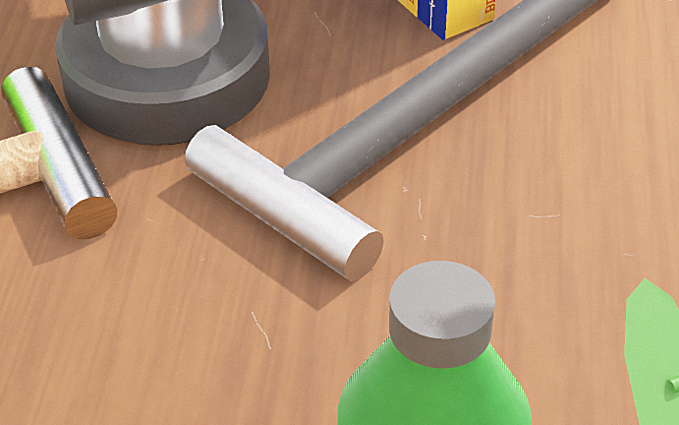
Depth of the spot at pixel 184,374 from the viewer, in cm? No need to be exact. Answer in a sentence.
Measured from the camera, the spot at pixel 184,374 is 59 centimeters away.

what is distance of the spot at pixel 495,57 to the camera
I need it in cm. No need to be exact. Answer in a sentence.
Seen from the camera, the spot at pixel 495,57 lies at a depth of 72 centimeters.

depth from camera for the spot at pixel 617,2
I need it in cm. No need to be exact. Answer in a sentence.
The distance between the lens and the spot at pixel 617,2 is 79 centimeters.

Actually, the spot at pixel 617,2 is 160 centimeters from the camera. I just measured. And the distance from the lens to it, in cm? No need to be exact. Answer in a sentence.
Relative to the camera, the spot at pixel 617,2 sits at a depth of 160 centimeters.

